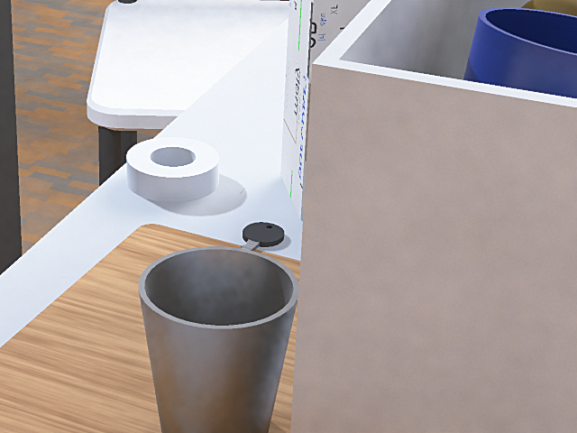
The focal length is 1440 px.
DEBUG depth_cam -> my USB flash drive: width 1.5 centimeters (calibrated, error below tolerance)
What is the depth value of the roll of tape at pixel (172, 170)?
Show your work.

Real size ≈ 6.3 cm
Edge pixels: (126, 170), (218, 170)
Size in the image = 218 − 126 = 92 px
Depth = focal length × real size / size in the image = 1440 × 6.3 / 92 = 98.6 cm
